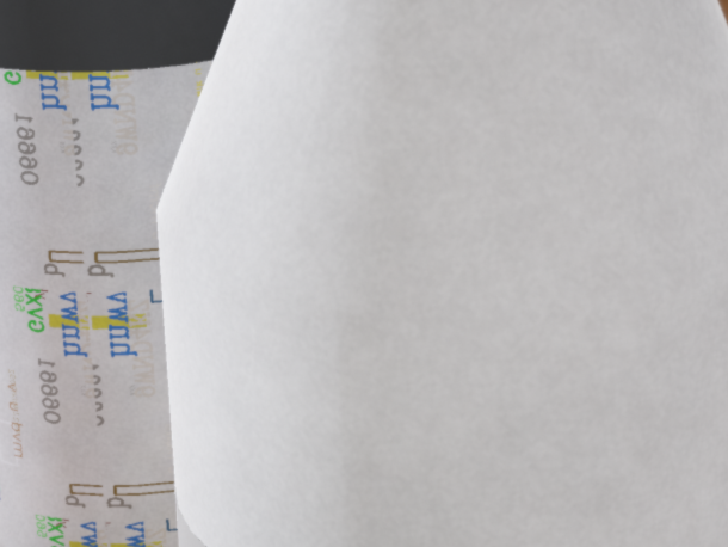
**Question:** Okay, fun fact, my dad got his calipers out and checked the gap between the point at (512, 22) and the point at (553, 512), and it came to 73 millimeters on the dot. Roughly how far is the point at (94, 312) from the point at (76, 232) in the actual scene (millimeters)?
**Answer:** 25

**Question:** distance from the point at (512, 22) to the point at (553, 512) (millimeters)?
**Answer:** 73

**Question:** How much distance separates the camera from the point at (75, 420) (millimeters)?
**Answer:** 630

